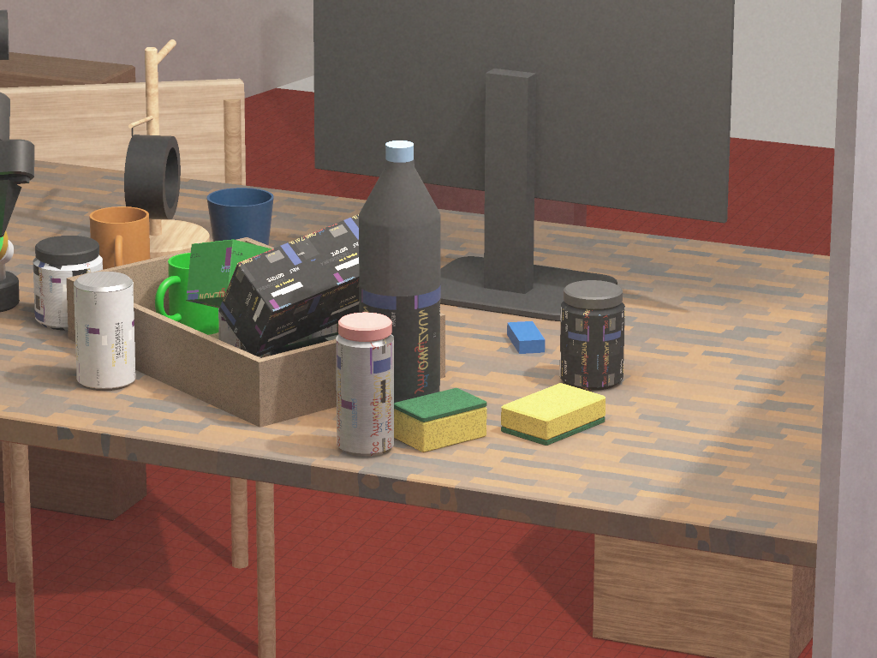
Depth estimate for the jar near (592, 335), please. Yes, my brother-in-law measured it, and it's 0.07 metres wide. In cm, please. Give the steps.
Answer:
Actual size ≈ 7.0 cm, as given
Endpoints: (560, 334), (623, 335)
Size in the image = sqrt((623 - 560)^2 + (335 - 334)^2) = 63 px
Focal length ≈ 3230 px
Distance = focal length * actual size / size in the image = 3230 * 7.0 / 63 = 358.9 cm
